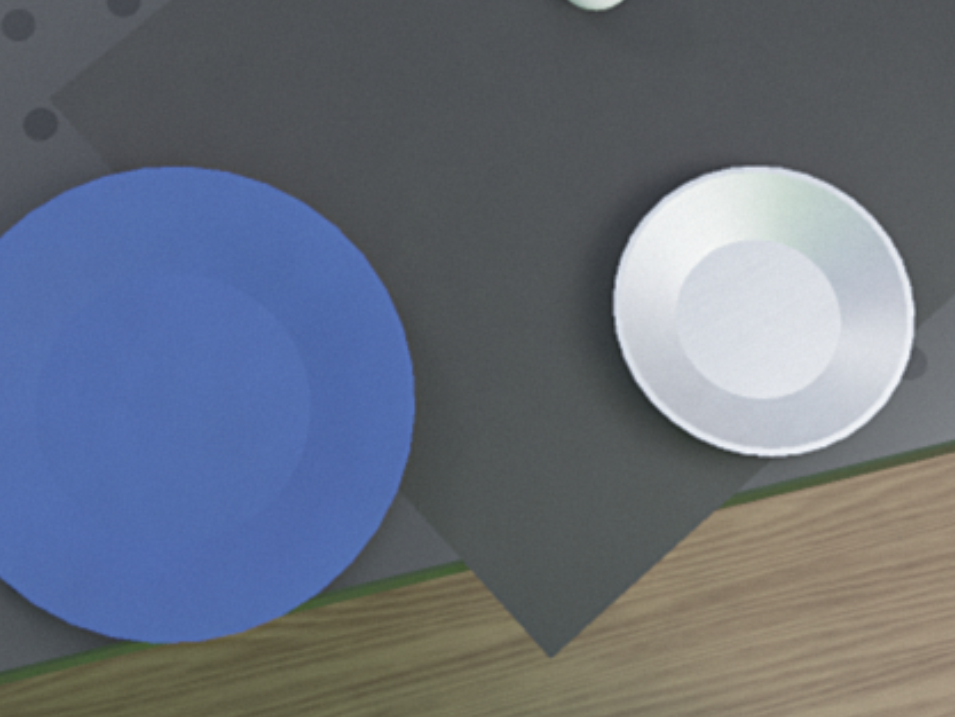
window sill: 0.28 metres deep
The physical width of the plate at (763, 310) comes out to 0.14 metres.
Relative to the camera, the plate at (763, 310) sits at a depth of 1.34 metres.
